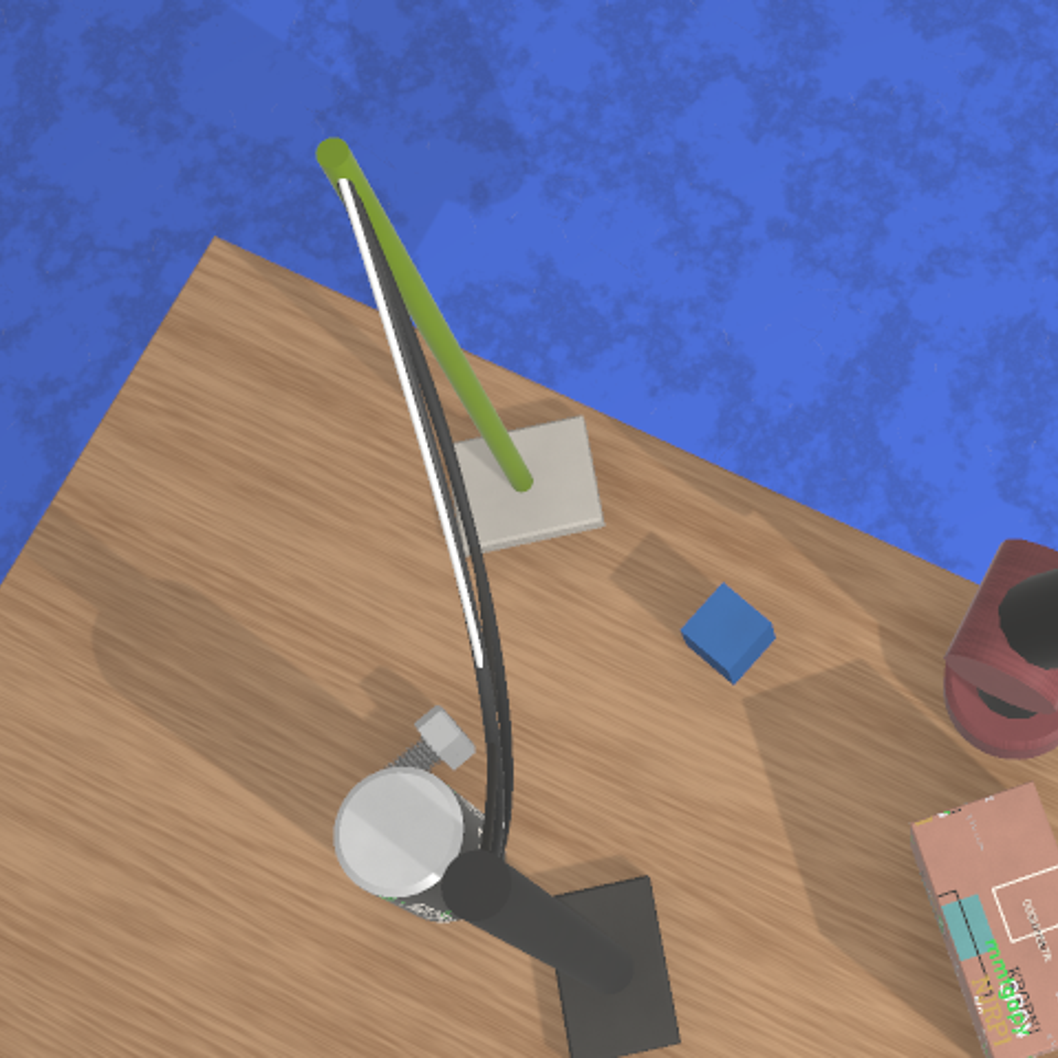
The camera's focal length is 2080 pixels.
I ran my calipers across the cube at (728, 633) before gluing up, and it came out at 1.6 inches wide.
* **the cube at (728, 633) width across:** 1.6 inches
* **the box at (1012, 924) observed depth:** 40.5 inches
